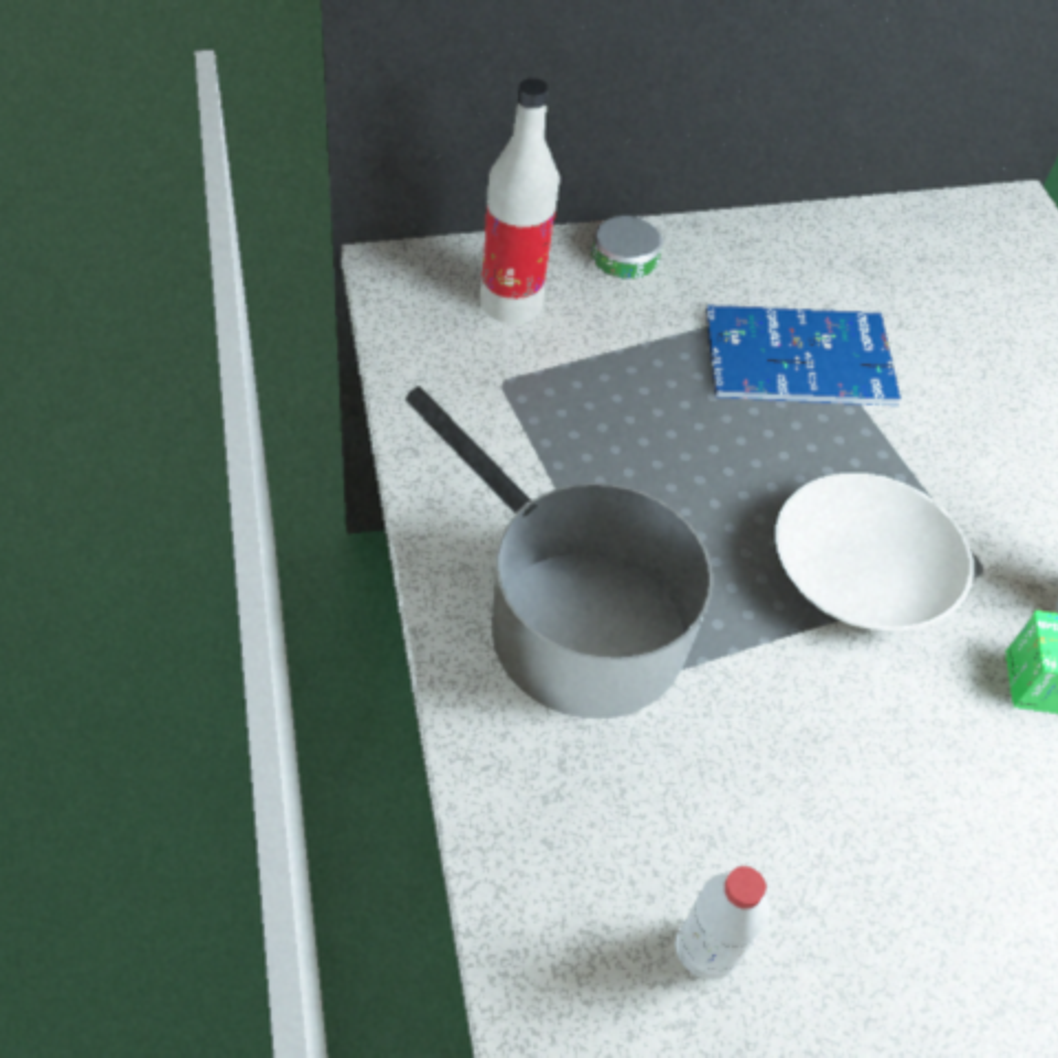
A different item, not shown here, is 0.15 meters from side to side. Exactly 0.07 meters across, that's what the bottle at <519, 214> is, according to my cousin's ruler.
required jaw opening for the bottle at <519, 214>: 0.07 meters
